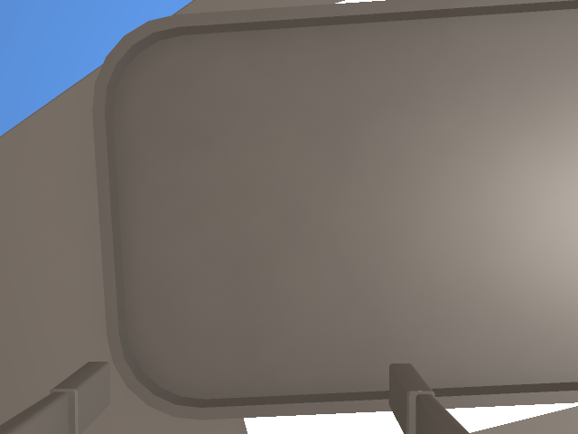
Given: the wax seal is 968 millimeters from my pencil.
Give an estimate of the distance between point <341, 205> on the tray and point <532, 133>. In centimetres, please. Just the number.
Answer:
11.3
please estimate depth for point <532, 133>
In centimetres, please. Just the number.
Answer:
19.4
